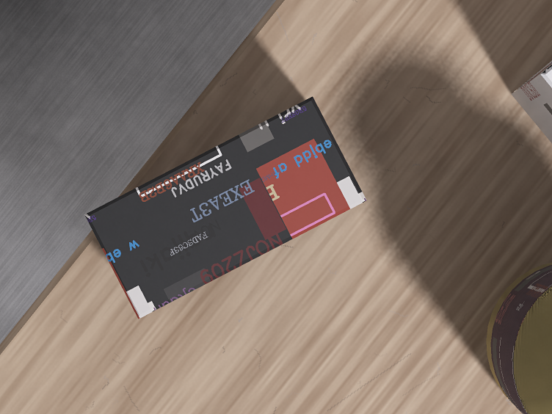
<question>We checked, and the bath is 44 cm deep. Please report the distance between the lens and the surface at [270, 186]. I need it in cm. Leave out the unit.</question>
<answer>46.5</answer>
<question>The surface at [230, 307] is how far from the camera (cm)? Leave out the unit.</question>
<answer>52.4</answer>
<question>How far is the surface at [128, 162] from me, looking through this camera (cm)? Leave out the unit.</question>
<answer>132.8</answer>
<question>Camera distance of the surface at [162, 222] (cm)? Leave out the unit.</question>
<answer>46.6</answer>
